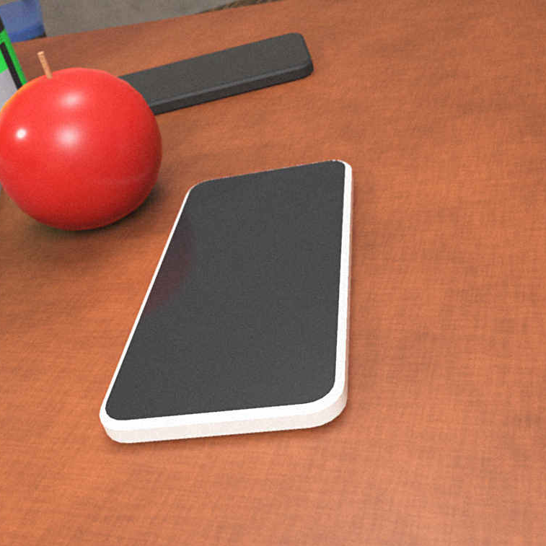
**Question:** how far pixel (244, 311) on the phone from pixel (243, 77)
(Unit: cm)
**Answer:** Approximately 22.4 centimetres.

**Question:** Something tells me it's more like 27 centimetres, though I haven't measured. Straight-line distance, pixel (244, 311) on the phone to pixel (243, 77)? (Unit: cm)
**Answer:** Approximately 22.4 centimetres.

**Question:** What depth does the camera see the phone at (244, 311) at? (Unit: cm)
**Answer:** Approximately 23.8 centimetres.

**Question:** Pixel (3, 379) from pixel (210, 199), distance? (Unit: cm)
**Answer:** Approximately 10.8 centimetres.

